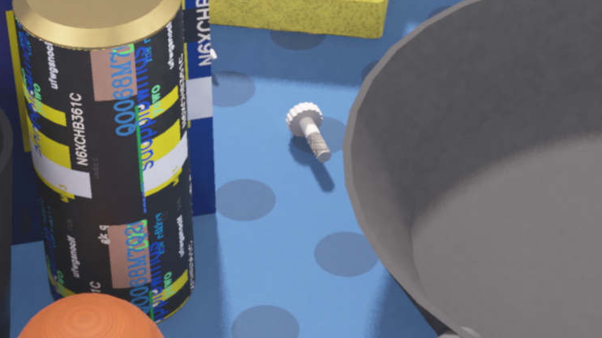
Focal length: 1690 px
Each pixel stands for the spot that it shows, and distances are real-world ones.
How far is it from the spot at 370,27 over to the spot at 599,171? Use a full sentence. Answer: As the crow flies, the spot at 370,27 to the spot at 599,171 is 4.9 inches.
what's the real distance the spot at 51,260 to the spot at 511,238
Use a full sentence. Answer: Between the spot at 51,260 and the spot at 511,238, the distance is 6.8 inches.
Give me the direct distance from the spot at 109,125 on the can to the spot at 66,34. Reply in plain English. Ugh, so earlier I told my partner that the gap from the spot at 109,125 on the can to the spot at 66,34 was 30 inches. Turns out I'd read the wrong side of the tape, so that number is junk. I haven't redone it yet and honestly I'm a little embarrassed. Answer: Straight-line distance, the spot at 109,125 on the can to the spot at 66,34: 1.4 inches.
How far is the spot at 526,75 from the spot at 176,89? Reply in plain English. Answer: Straight-line distance, the spot at 526,75 to the spot at 176,89: 7.9 inches.
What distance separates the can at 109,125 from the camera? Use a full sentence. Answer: The depth of the can at 109,125 is 21 inches.
